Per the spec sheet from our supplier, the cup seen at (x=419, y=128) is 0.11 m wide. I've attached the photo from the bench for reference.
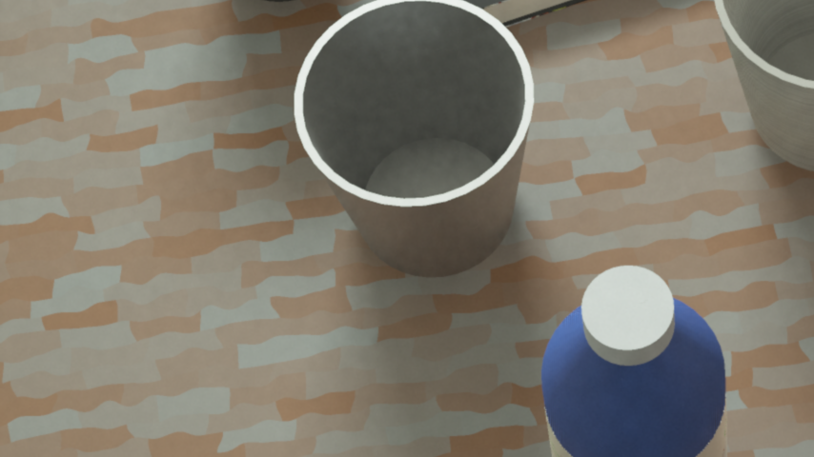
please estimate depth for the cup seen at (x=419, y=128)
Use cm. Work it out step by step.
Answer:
True span ~ 11.0 cm (as stated)
Opposite edges: (332, 191), (528, 63)
Apparent span = sqrt((528 - 332)**2 + (191 - 63)**2) = 234 px
Focal length ~ 3280 px
Distance from the camera = focal length * true span / apparent span = 3280 * 11.0 / 234 = 154.2 cm
